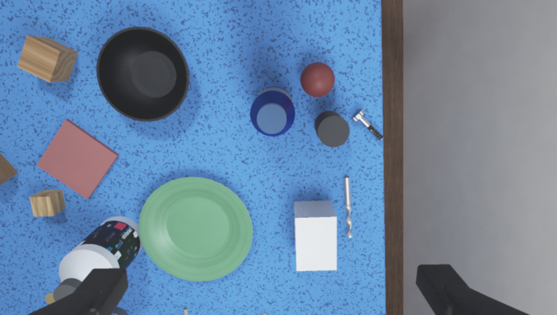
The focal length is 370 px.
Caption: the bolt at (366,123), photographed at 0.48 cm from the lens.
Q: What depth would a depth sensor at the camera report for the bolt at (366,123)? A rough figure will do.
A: It looks closer to 0.48 m, so I'd double-check that 0.48 cm.
